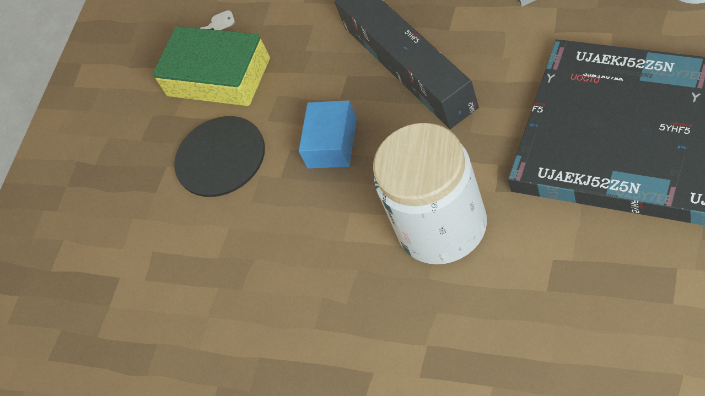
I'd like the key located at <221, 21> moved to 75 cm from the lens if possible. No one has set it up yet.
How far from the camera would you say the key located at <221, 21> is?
Approximately 128 cm.
